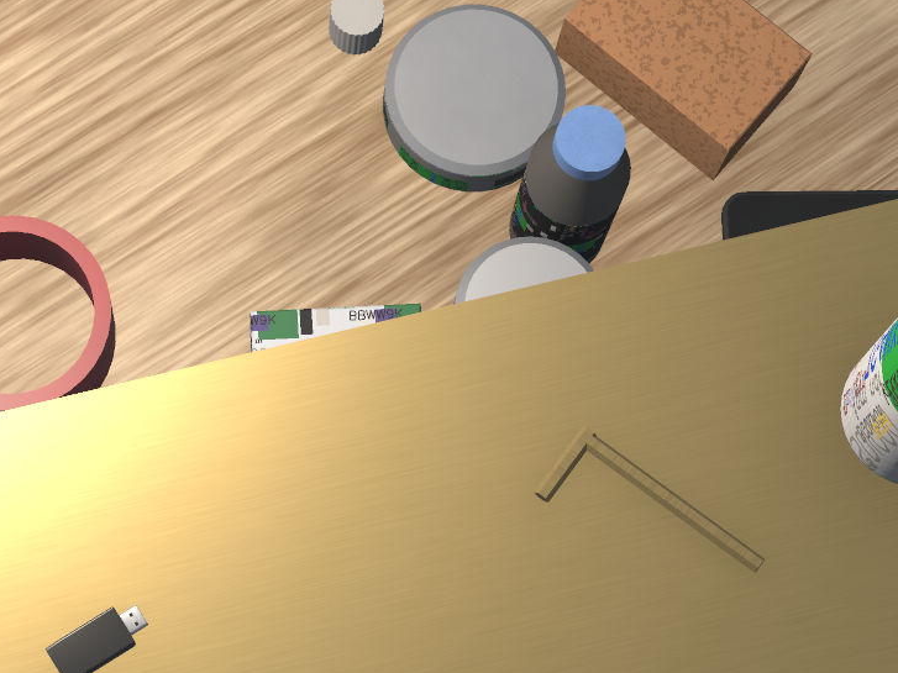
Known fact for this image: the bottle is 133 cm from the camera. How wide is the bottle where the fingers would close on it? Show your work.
Depth ≈ 133.0 cm (given)
Endpoints: (528, 164), (624, 194)
Size in pixels = √((624 − 528)² + (194 − 164)²) = 101 px
Focal length ≈ 2930 px
True size = depth × size in pixels / focal length = 133.0 × 101 / 2930 = 4.6 cm
